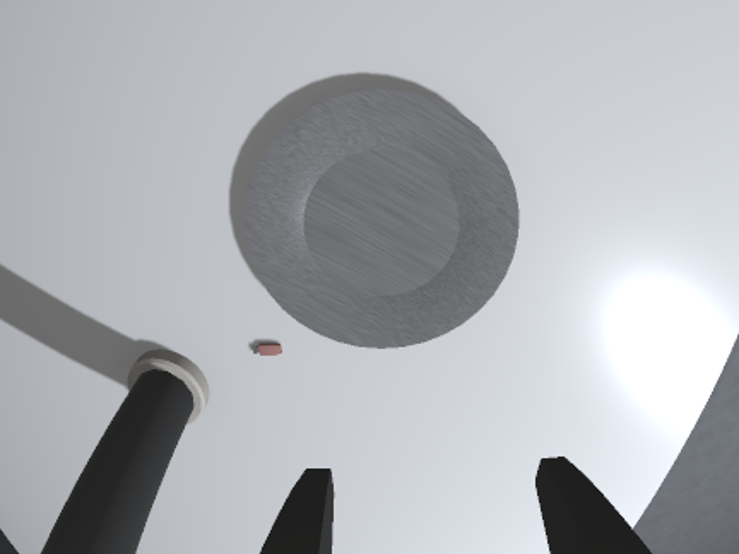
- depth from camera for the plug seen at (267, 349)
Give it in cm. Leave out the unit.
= 44.7
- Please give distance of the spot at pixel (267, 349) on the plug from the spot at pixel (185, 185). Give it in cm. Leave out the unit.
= 17.1
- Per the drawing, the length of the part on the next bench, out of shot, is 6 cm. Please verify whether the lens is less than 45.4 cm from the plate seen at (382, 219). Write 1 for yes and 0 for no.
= 1
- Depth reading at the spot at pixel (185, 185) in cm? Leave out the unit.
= 38.6
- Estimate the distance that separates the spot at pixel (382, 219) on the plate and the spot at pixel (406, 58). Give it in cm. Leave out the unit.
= 13.1
